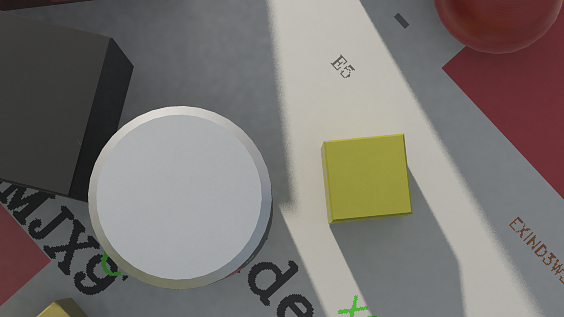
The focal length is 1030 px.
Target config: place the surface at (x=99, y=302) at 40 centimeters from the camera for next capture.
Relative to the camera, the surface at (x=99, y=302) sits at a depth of 51.8 centimeters.
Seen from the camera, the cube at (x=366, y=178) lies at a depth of 48.6 centimeters.
